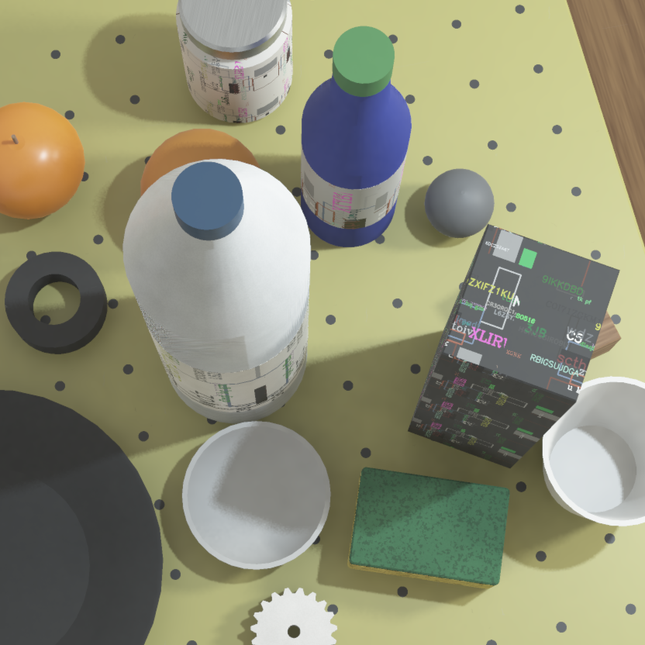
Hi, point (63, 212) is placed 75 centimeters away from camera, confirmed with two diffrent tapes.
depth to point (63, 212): 75 centimeters
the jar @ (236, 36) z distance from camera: 67.8 centimeters
